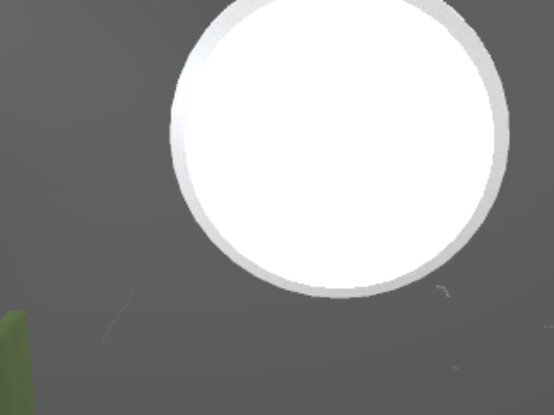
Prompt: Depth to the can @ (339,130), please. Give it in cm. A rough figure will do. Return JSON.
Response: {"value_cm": 19}

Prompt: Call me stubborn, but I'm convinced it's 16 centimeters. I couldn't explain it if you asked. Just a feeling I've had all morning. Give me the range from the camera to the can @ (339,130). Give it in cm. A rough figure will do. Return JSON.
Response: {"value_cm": 19}

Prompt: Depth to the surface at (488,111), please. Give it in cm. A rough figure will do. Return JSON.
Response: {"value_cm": 18}

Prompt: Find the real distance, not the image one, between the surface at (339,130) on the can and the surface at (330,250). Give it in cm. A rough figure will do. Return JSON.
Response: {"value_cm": 3}

